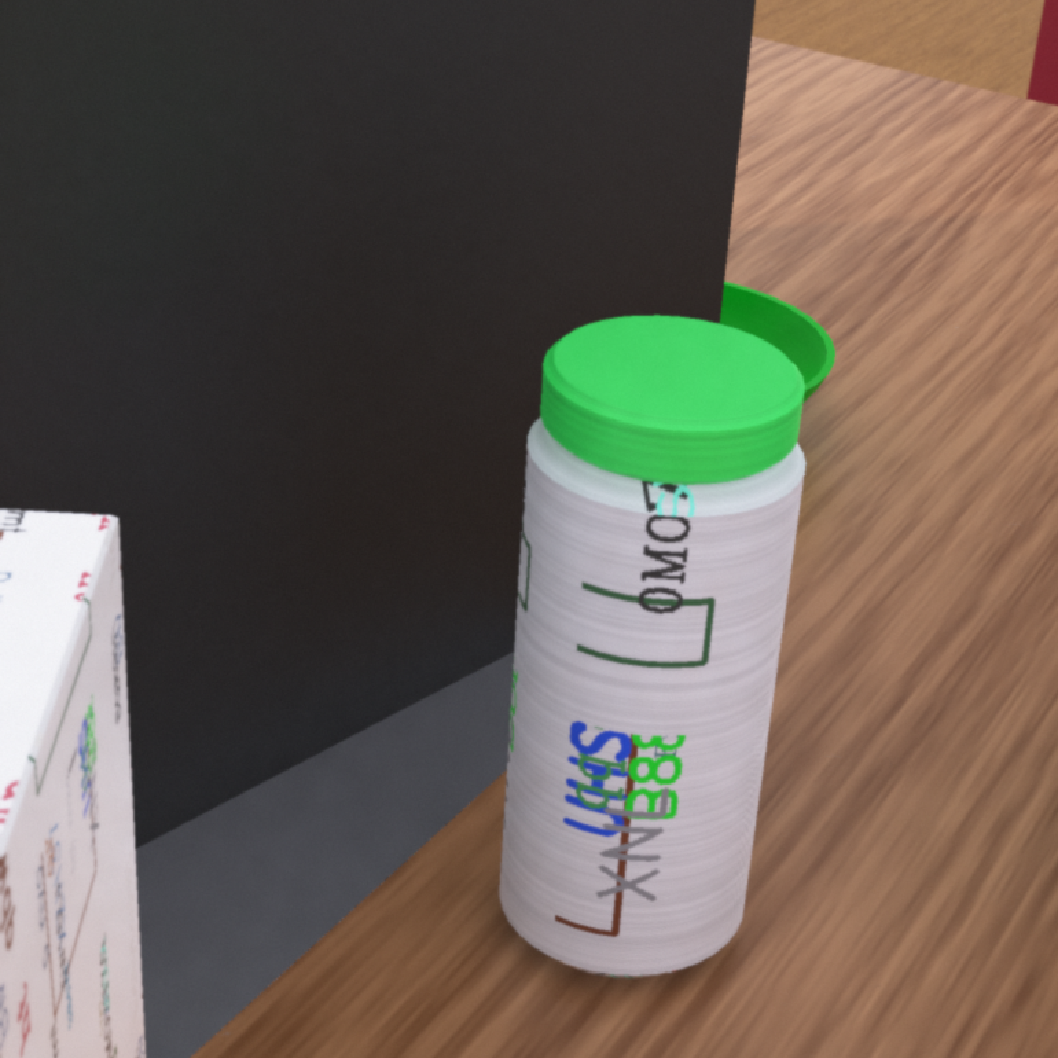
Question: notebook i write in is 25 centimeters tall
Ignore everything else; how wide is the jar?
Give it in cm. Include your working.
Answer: Distance from the camera ≈ 46.8 cm
Edges: (516, 639), (778, 655)
Apparent size = sqrt((778 - 516)^2 + (655 - 639)^2) = 262 px
Focal length ≈ 2130 px
True size = distance from the camera * apparent size / focal length = 46.8 * 262 / 2130 = 5.8 cm
